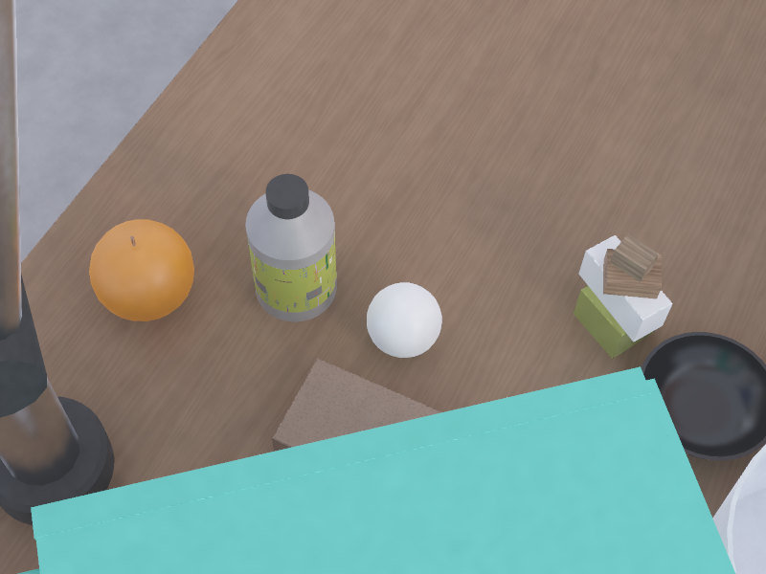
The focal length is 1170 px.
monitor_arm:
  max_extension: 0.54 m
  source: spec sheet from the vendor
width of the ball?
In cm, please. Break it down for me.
Distance ~ 86.4 cm
Opposite edges: (367, 320), (440, 320)
Size in pixels = 440 - 367 = 73 px
Physical size = distance * size in pixels / focal length = 86.4 * 73 / 1170 = 5.4 cm
